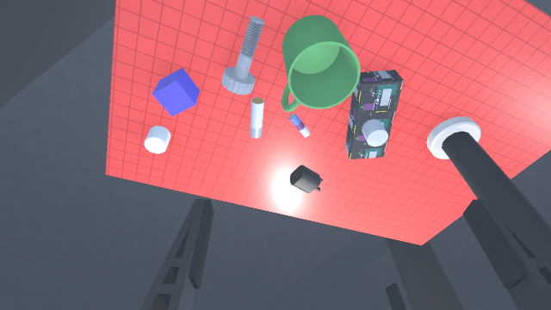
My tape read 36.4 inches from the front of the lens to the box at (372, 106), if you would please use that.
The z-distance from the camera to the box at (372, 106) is 36.4 inches.
